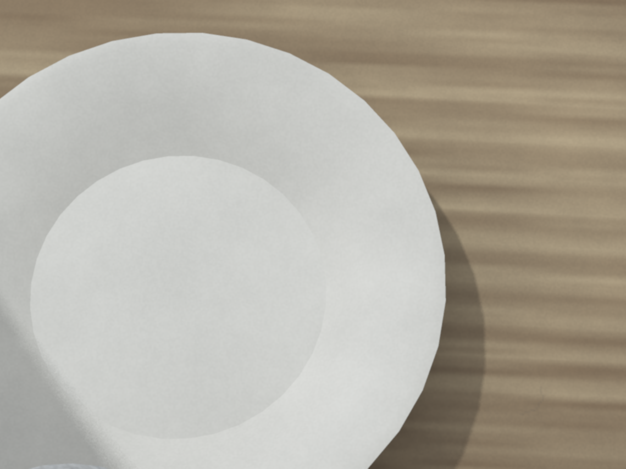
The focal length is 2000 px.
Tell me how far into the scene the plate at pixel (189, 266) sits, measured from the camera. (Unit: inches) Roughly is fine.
21 inches
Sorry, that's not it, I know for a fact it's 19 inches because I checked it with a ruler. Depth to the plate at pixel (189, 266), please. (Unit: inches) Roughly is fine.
19 inches
